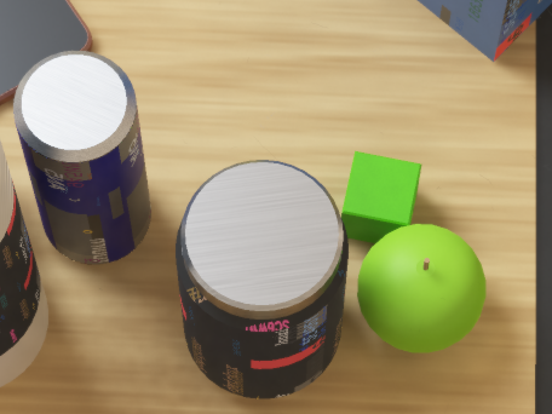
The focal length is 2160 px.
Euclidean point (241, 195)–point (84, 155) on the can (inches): 2.7
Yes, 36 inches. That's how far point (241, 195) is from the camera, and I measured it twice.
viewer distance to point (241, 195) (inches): 36
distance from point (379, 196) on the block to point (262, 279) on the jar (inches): 5.1
